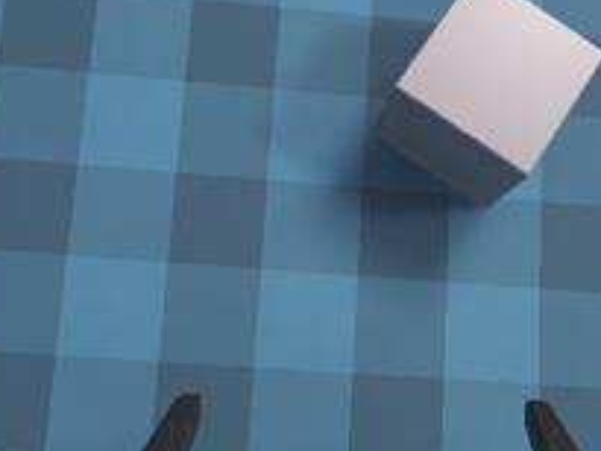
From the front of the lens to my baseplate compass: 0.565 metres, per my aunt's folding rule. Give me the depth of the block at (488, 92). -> 0.216 metres
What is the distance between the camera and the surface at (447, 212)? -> 0.25 metres
